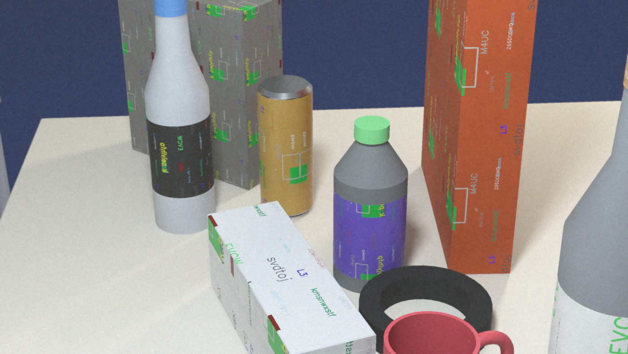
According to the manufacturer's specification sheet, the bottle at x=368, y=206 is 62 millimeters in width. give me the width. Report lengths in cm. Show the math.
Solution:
Real size ≈ 6.2 cm (given)
There's nothing to calculate: the width is 6.2 cm.
